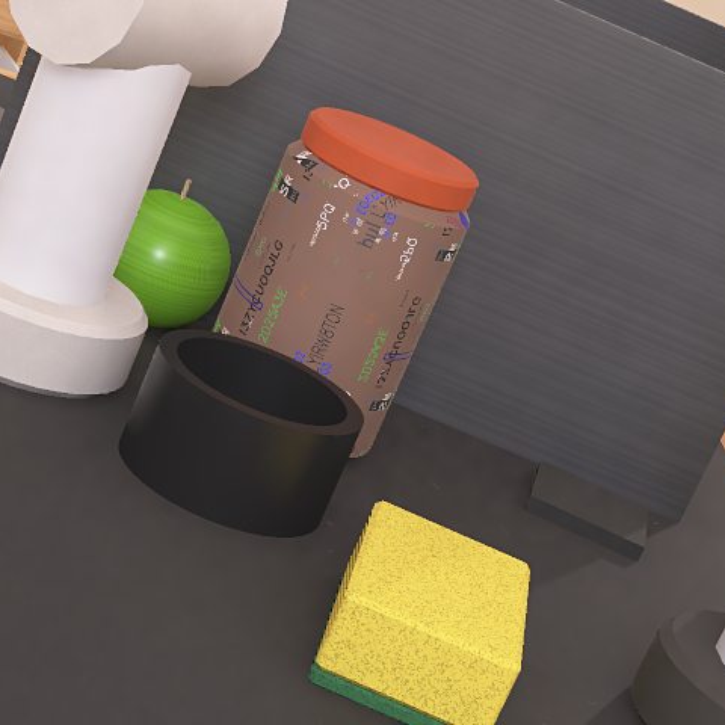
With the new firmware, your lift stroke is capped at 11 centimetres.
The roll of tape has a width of 9 centimetres.
